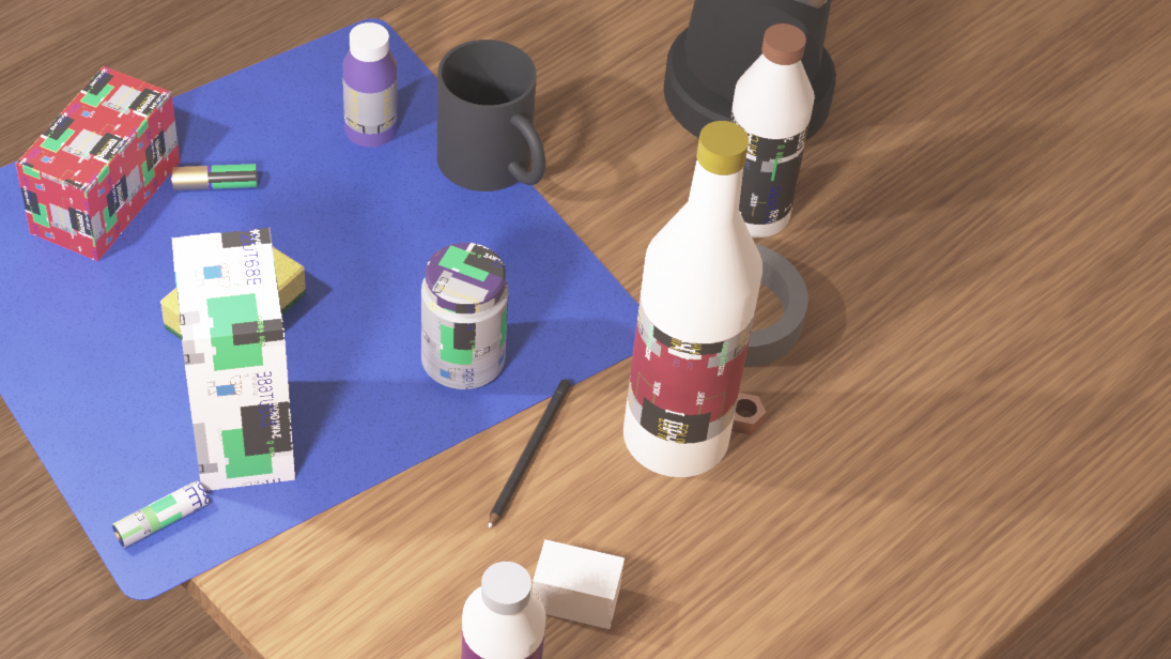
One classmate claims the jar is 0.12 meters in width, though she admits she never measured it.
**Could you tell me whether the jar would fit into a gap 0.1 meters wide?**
yes

